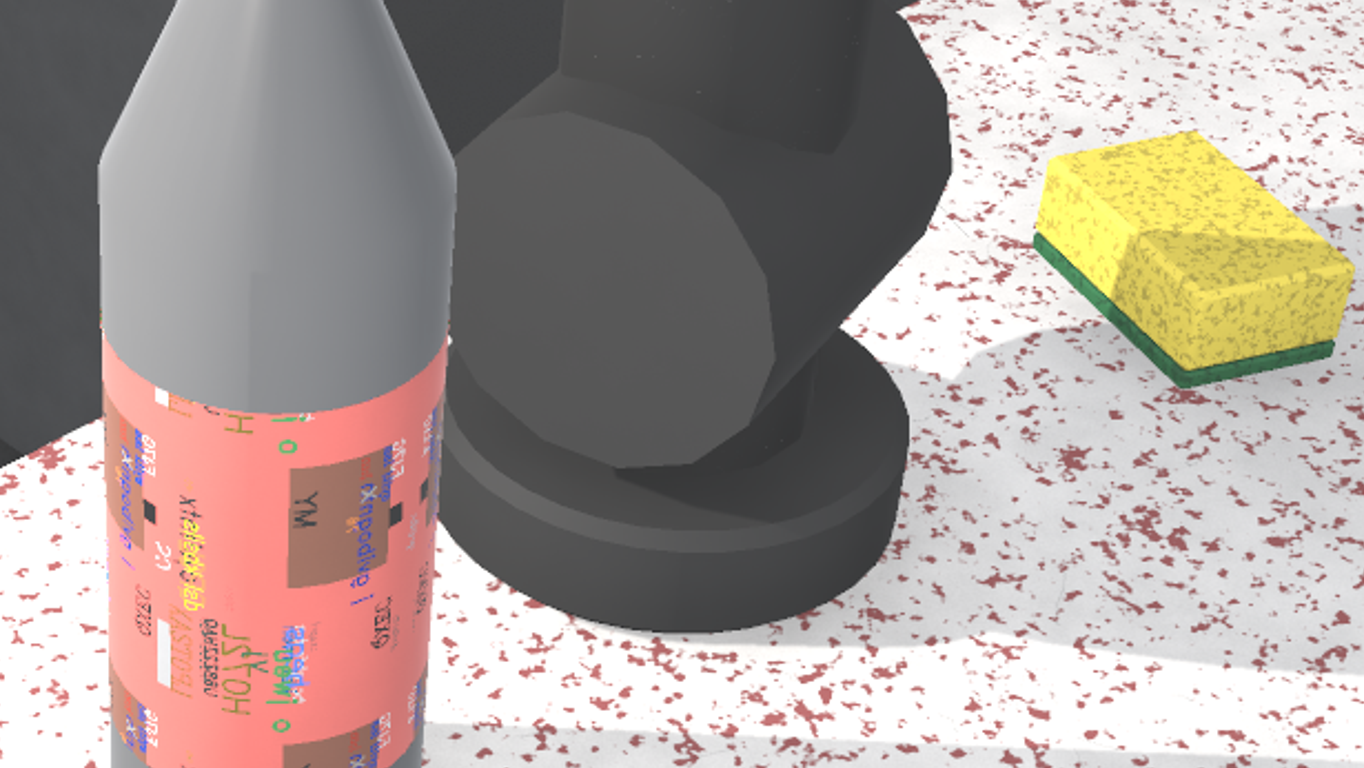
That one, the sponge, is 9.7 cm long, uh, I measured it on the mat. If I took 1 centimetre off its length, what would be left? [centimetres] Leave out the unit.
8.7
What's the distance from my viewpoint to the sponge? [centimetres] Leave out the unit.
89.6
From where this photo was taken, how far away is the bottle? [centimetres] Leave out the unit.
61.3
